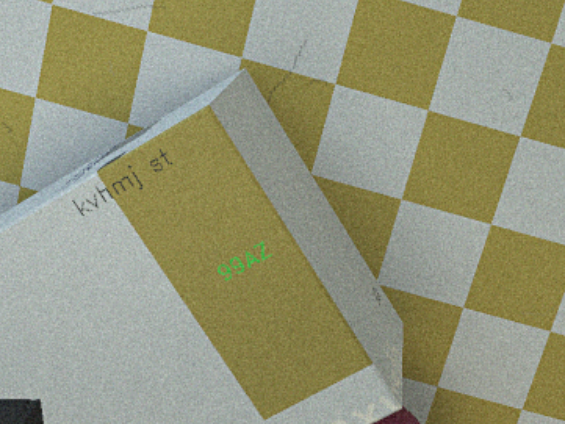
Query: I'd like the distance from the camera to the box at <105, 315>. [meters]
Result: Approximately 0.268m
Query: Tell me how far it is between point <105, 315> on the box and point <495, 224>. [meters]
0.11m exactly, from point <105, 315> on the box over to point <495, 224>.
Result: 0.11m
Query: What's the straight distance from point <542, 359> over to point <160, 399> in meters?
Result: Approximately 0.114m
